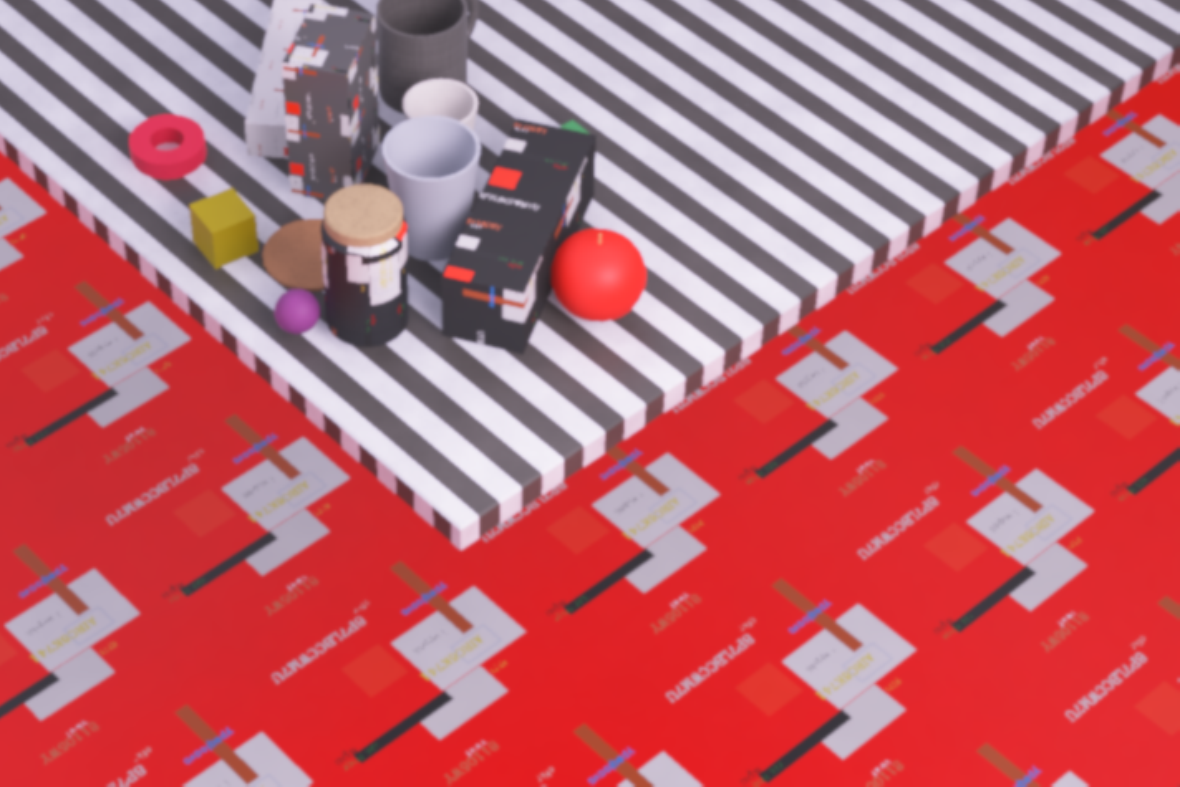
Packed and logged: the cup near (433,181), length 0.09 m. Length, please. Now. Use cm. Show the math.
Physical span ≈ 9.0 cm, as given
No estimate is needed, so the answer is 9.0 cm.
